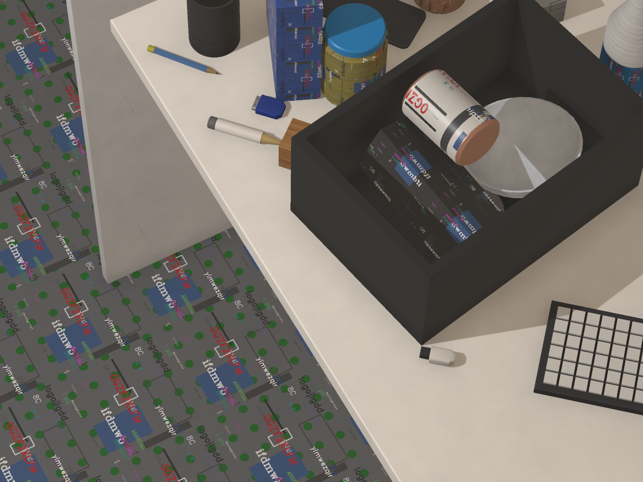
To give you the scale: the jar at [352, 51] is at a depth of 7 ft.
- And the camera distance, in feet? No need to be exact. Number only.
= 7
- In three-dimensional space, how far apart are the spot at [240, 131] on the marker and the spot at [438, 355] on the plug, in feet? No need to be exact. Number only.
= 1
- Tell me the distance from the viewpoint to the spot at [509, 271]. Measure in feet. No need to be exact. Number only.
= 7
